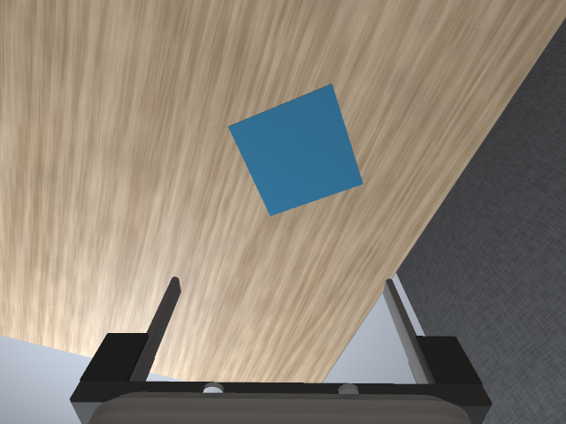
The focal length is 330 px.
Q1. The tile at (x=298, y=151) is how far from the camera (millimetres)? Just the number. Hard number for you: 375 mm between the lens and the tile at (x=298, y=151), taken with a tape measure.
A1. 375

